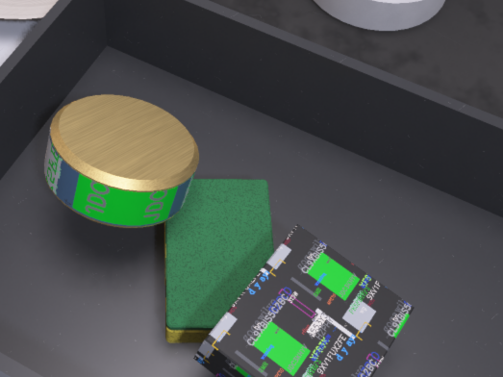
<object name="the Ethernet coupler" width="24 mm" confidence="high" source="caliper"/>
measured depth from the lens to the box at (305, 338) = 348 mm.
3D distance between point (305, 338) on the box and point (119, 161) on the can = 132 mm.
